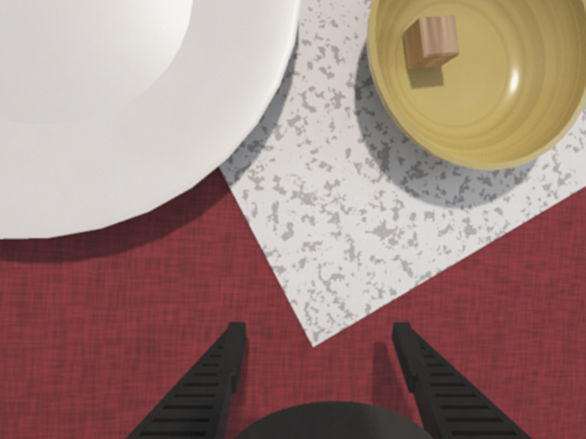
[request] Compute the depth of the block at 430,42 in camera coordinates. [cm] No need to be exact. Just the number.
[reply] 18
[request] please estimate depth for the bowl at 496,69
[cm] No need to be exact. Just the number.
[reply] 21
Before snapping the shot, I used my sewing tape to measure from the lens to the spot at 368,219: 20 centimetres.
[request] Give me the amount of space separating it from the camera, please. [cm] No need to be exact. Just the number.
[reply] 20
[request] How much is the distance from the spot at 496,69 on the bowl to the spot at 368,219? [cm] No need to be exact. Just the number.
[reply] 11
